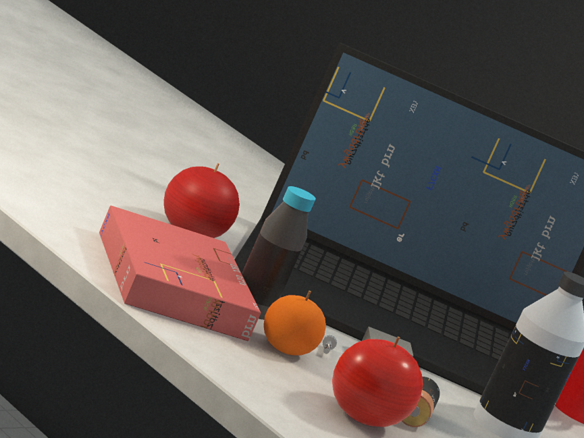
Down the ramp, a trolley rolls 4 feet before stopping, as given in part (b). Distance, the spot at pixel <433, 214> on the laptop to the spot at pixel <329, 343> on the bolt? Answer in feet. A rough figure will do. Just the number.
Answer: 1
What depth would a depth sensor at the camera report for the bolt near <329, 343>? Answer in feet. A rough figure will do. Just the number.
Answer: 7
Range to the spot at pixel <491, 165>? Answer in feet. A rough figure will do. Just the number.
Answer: 8
